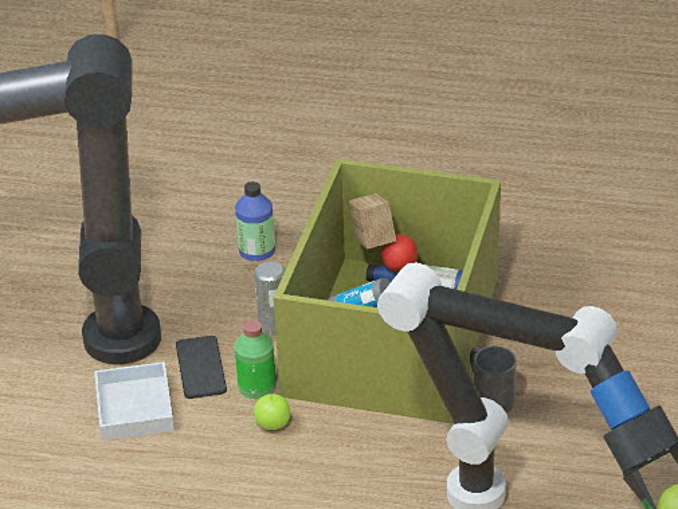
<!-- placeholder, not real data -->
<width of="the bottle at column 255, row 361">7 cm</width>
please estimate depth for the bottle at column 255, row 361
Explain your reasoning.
Real span ≈ 6.3 cm
Endpoints: (235, 361), (273, 358)
Span in pixels = √((273 - 235)² + (361 - 358)²) = 38 px
Focal length ≈ 1850 px
Distance = focal length × real span / span in pixels = 1850 × 6.3 / 38 = 306.7 cm
